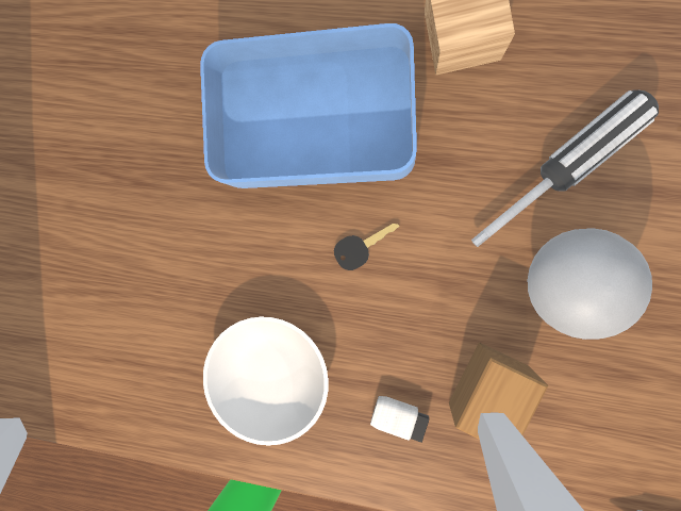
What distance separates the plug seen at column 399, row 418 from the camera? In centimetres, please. about 35.6 centimetres
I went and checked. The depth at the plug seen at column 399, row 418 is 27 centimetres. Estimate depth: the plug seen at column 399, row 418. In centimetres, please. 27 centimetres
